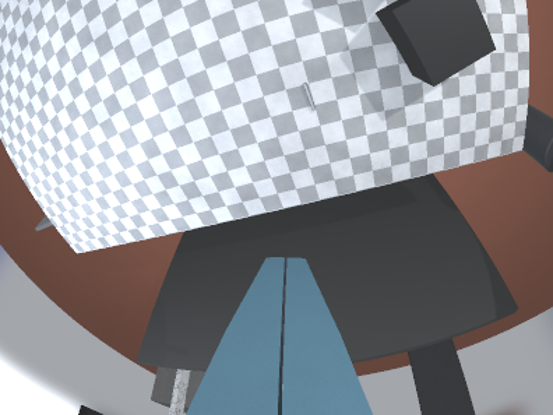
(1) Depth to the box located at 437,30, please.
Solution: About 6.7 inches
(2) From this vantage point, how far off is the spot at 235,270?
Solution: About 30 inches
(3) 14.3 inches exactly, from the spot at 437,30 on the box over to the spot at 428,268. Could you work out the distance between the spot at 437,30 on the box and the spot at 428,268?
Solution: 14.3 inches
